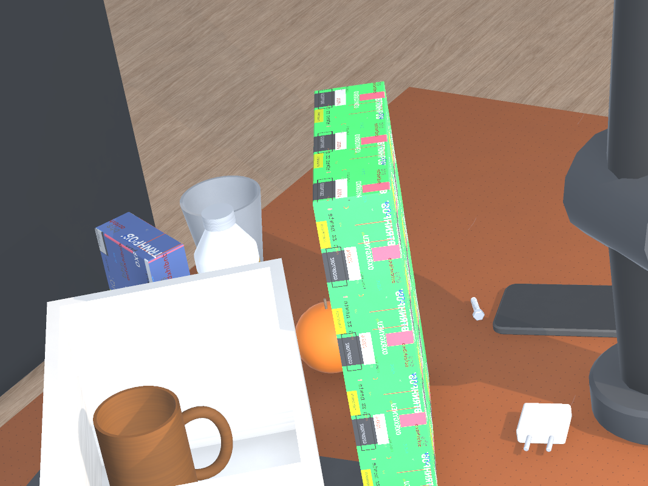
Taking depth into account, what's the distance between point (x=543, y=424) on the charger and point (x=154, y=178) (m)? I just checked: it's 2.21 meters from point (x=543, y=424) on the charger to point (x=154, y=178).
I get 2.21 meters.
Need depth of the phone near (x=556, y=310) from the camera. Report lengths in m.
Depth: 1.53 meters.
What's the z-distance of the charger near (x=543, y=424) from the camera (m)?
It's 1.39 meters away.
